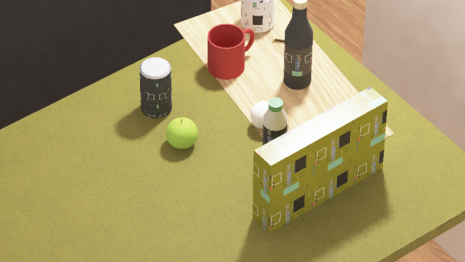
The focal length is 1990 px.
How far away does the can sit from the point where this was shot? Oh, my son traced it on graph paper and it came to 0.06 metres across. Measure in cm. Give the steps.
Real size ≈ 6.0 cm (as stated)
Edges: (140, 88), (171, 87)
Size in pixels = √((171 − 140)² + (88 − 87)²) = 31 px
Distance = focal length × real size ÷ size in pixels = 1990 × 6.0 ÷ 31 = 385.2 cm
